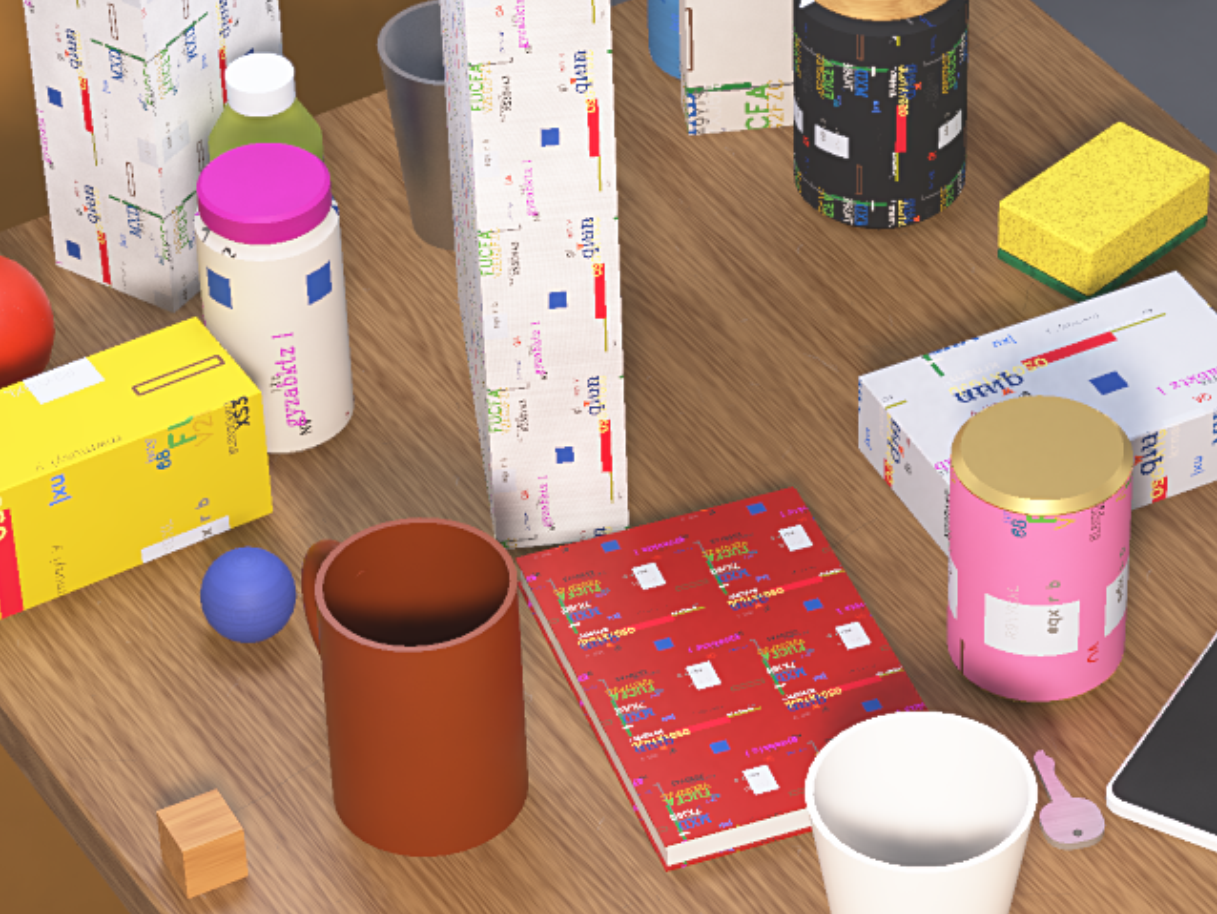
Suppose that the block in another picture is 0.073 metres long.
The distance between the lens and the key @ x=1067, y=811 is 1.97 metres.
